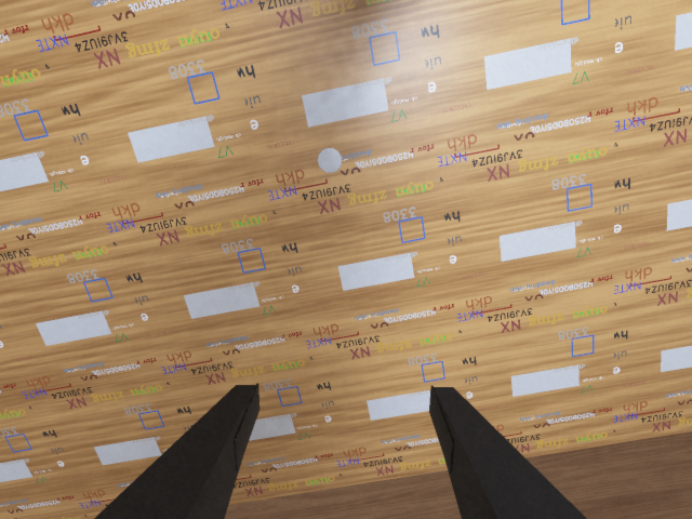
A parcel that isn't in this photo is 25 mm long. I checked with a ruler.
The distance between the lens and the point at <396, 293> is 433 mm.
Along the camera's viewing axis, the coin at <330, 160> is 389 mm out.
